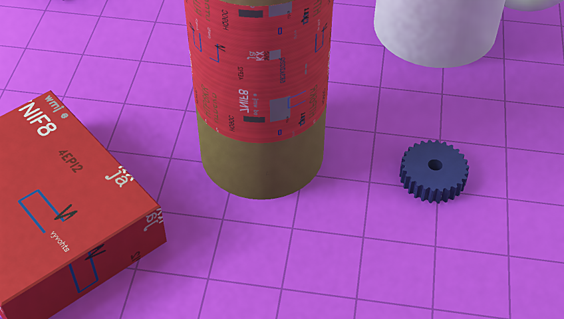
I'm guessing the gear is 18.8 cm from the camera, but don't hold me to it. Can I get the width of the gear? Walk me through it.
Distance from the camera ~ 39.3 cm
Endpoints: (401, 165), (467, 178)
Span in the image = sqrt((467 - 401)**2 + (178 - 165)**2) = 67 px
Focal length ~ 840 px
Actual span = distance from the camera * span in the image / focal length = 39.3 * 67 / 840 = 3.1 cm
